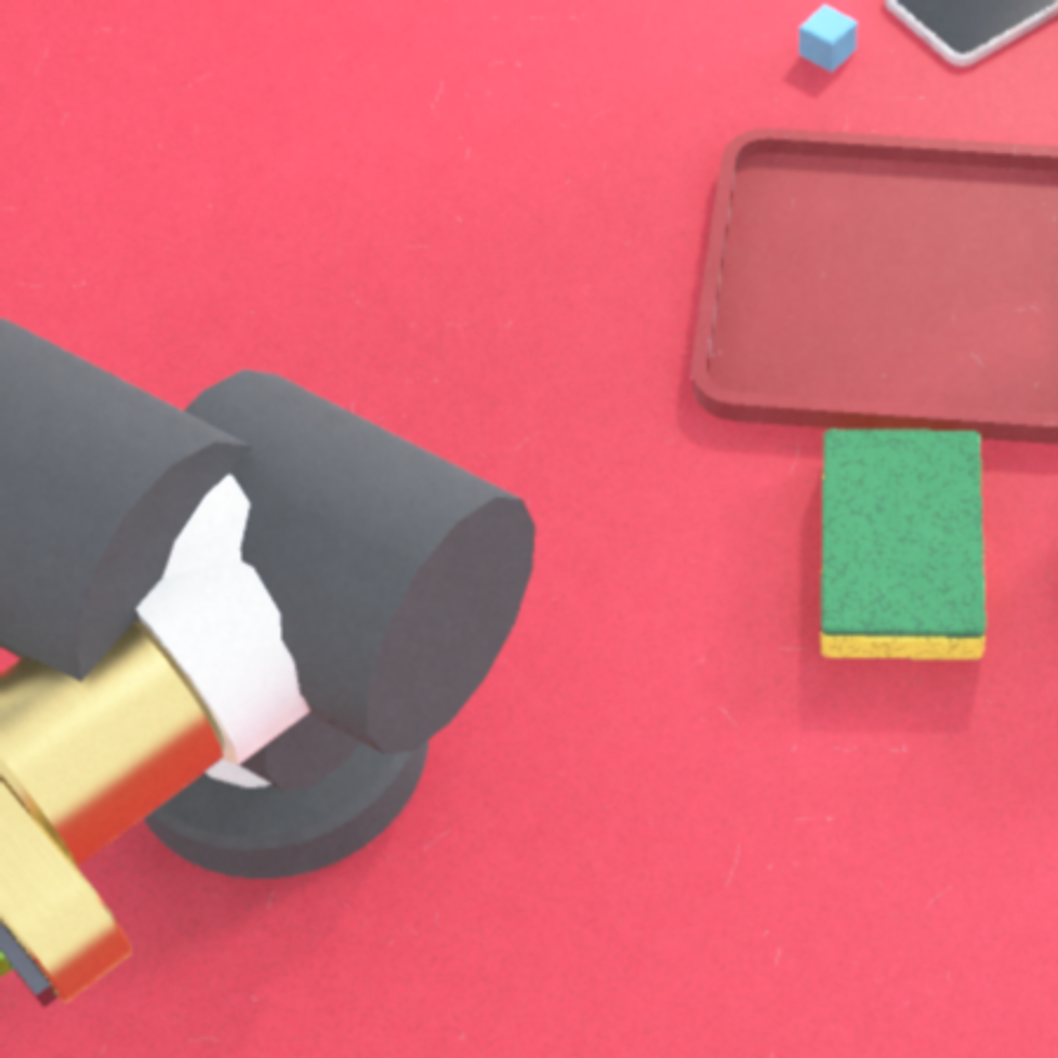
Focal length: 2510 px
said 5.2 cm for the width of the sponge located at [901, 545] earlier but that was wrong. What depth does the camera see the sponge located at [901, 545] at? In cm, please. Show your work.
Physical size ≈ 7.2 cm
Opposite edges: (824, 543), (982, 545)
Size in pixels = sqrt((982 - 824)^2 + (545 - 543)^2) = 158 px
Depth = focal length * physical size / size in pixels = 2510 * 7.2 / 158 = 114.4 cm
